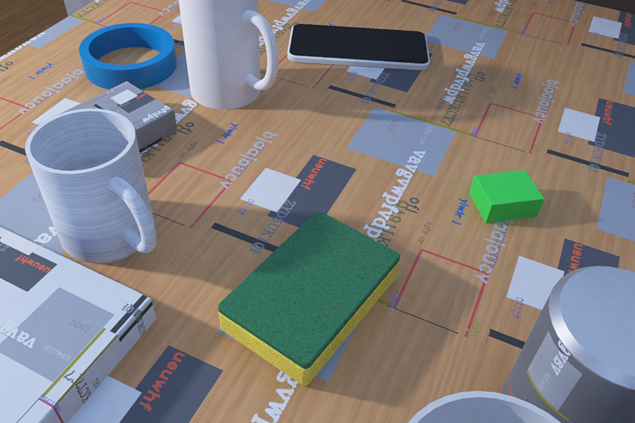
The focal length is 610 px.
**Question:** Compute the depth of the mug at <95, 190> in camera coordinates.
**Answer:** 40.2 centimeters.

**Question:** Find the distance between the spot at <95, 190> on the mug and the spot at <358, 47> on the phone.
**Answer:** 37.1 centimeters.

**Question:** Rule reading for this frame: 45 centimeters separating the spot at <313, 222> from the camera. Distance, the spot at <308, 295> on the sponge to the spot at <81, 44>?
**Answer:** 39.3 centimeters.

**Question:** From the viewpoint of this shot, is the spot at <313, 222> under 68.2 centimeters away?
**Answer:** Yep.

